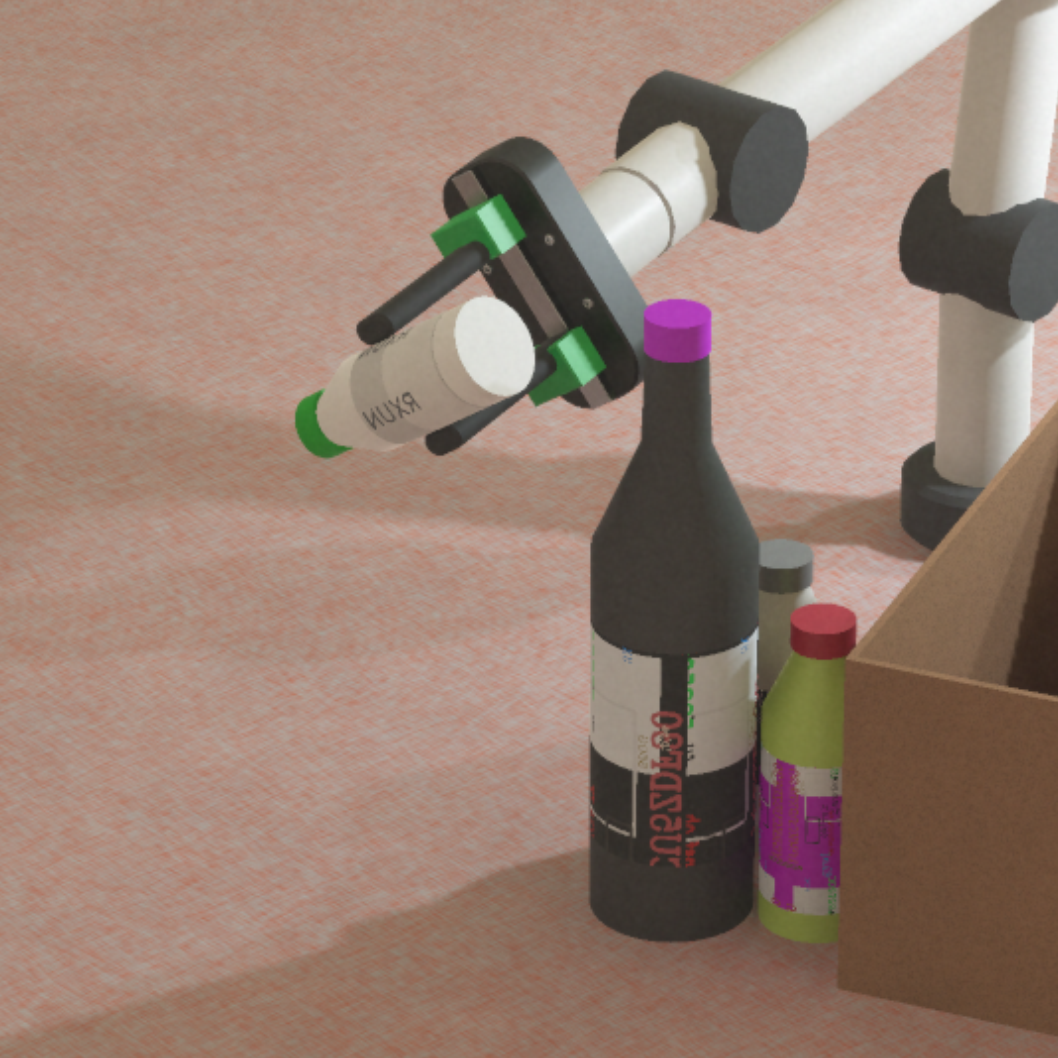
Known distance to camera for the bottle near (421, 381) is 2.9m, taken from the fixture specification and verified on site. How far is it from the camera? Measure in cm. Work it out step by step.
Distance from the camera: about 290.0 cm (from the question)
There's nothing to calculate: the depth is 290.0 cm.
